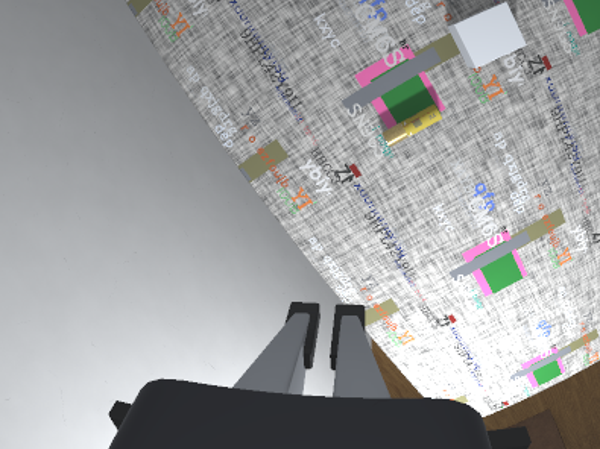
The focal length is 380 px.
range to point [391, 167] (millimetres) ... 414
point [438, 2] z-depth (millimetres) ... 325
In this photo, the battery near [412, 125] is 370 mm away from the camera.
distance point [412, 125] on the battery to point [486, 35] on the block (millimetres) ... 123
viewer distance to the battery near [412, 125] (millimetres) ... 370
